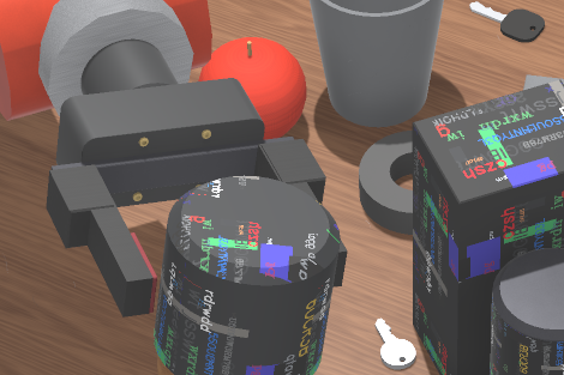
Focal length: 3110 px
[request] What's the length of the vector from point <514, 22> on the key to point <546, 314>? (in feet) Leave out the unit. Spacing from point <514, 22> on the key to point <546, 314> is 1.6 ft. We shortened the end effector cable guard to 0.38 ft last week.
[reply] 1.6
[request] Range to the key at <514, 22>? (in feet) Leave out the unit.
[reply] 8.5
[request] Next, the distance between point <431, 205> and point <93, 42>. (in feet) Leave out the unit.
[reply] 0.9
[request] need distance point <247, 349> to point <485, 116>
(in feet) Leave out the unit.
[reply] 1.1
